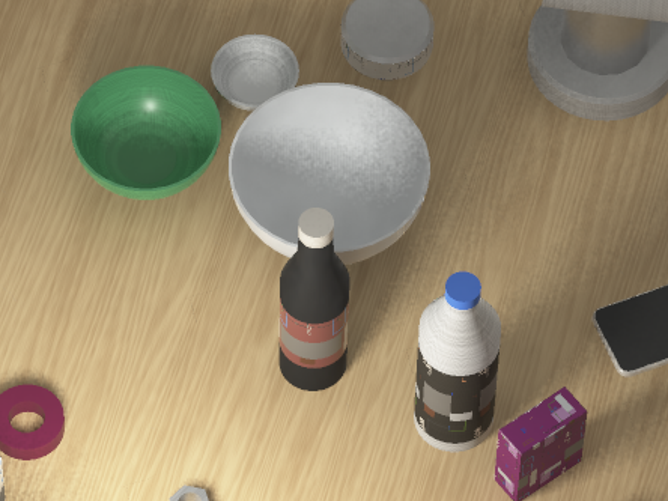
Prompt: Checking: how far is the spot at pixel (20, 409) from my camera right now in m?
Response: 4.27

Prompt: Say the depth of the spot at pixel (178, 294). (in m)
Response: 4.34

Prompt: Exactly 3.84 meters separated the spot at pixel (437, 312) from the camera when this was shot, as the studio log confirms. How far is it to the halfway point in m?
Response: 1.92

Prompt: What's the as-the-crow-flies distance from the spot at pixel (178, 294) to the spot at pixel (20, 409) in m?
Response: 0.17

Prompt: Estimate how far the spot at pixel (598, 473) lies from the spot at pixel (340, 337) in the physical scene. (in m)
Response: 0.24

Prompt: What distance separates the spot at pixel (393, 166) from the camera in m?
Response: 4.08

